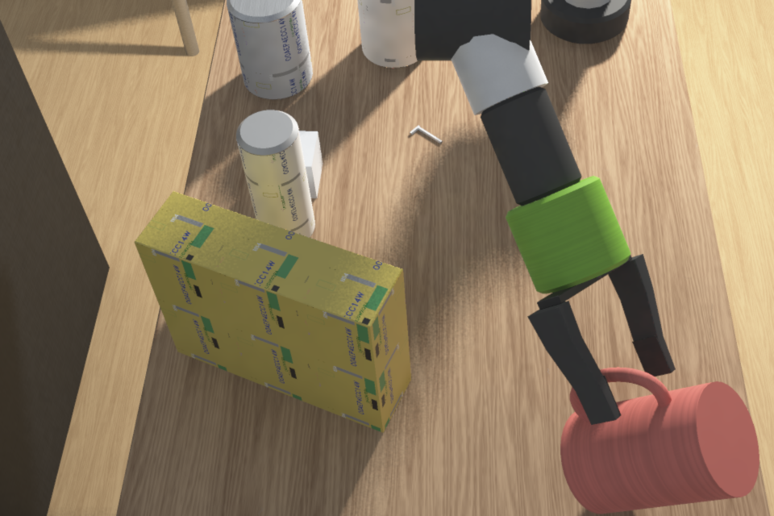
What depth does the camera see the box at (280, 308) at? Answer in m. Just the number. 0.767
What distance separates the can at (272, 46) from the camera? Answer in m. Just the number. 1.037
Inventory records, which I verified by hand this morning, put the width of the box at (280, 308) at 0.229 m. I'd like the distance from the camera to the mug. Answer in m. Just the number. 0.706
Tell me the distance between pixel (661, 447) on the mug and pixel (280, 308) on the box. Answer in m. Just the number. 0.285
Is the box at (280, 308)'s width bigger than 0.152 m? Yes
